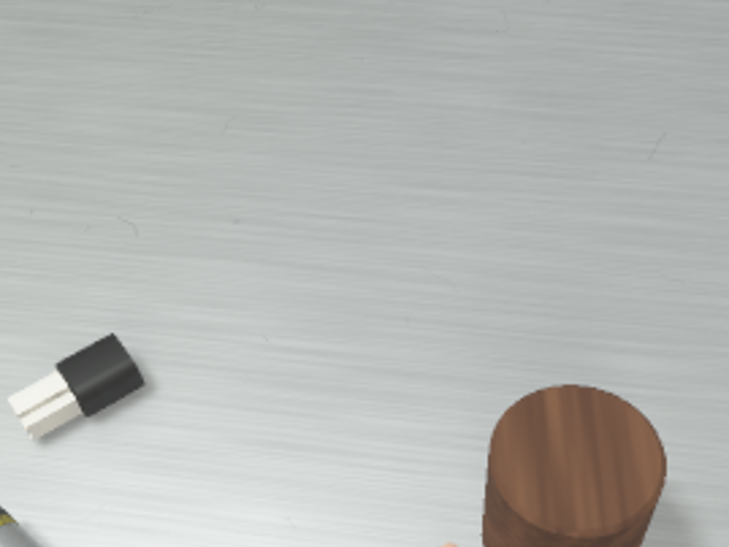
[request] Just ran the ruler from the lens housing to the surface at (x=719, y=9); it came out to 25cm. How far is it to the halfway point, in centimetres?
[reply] 12.5 cm
